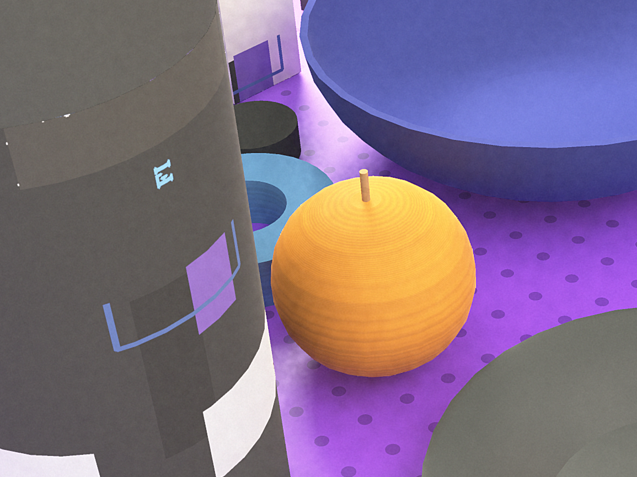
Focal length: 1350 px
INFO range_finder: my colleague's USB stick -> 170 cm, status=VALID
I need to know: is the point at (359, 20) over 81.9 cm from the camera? no
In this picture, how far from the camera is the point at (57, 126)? 26.6 cm
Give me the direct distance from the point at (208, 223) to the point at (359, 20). 26.1 cm
